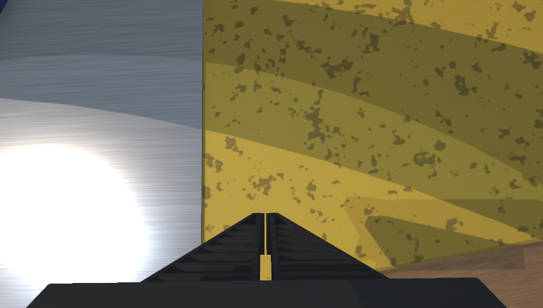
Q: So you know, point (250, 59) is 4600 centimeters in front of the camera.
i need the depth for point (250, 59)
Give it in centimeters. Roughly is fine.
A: 4600 centimeters can't be right. It looks like about 22 centimeters.
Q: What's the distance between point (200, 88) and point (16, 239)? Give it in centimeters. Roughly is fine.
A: 14 centimeters
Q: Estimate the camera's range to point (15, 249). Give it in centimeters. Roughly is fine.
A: 21 centimeters
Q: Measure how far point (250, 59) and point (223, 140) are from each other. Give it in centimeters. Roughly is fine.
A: 5 centimeters
